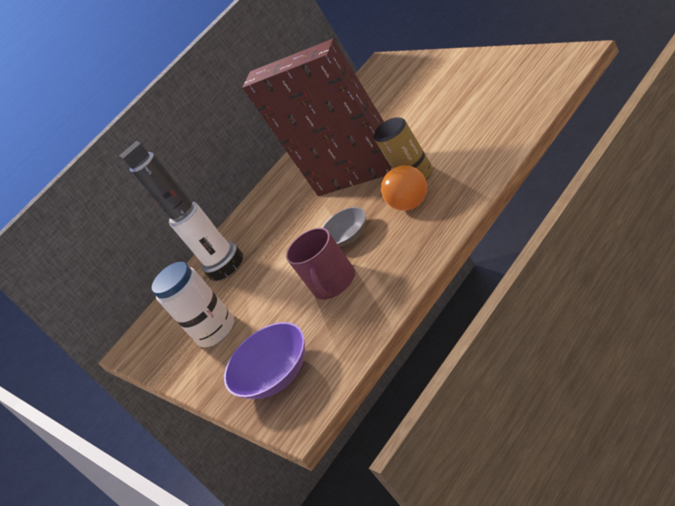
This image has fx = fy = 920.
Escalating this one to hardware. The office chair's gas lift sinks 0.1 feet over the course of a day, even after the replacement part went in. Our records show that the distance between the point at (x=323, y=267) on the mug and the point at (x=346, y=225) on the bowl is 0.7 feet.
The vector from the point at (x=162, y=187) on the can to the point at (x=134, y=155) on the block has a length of 0.3 feet.
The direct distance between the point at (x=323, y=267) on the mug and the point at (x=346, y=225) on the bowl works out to 0.7 feet.
